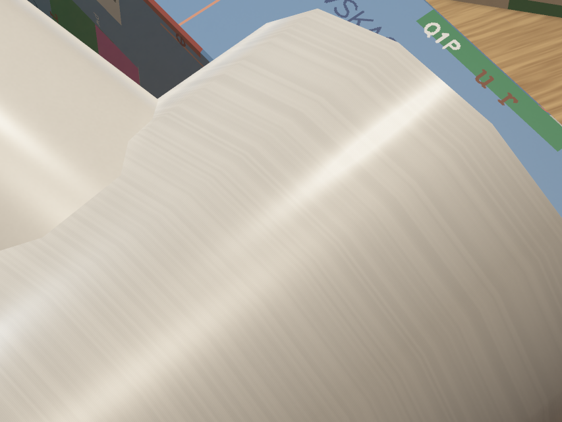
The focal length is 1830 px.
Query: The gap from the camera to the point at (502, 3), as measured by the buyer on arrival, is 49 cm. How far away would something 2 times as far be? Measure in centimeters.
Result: 98 cm
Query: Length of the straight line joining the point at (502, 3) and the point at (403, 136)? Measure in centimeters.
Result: roughly 30 cm
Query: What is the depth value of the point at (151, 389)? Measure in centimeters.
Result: roughly 18 cm
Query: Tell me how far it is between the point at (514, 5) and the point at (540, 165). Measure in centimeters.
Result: roughly 20 cm
